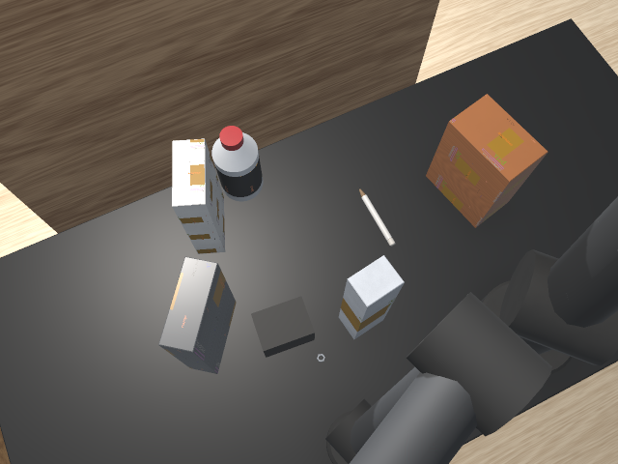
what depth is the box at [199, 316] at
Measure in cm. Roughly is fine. 61
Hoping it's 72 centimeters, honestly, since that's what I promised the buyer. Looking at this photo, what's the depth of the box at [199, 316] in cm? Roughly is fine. 61
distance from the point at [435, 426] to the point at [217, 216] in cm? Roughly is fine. 50
